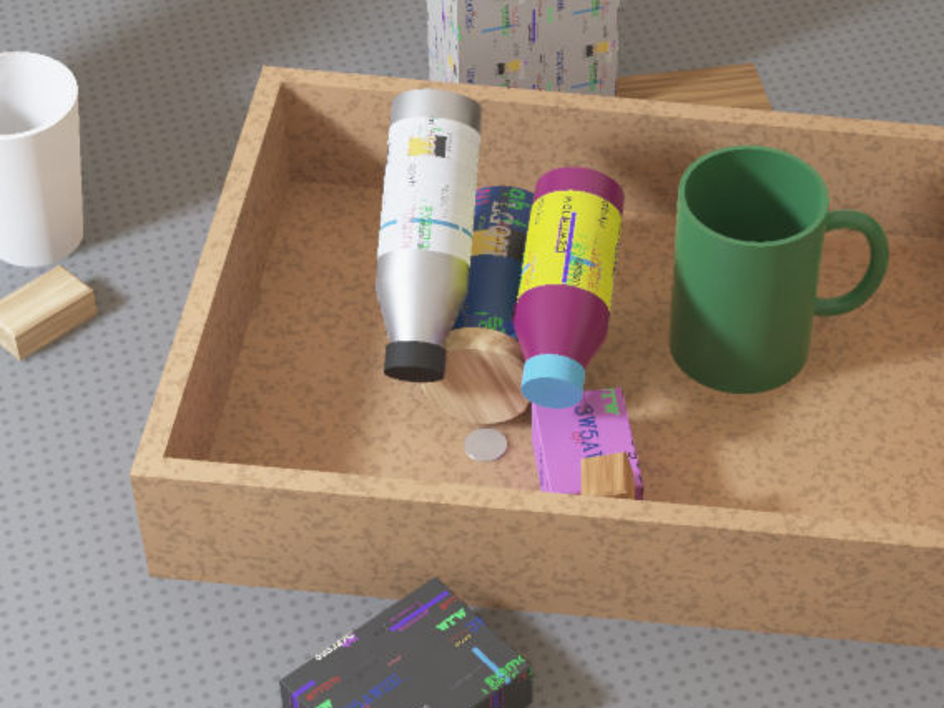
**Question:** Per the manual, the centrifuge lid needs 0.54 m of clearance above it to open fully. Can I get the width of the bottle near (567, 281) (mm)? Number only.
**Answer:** 46

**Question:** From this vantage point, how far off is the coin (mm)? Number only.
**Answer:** 1142

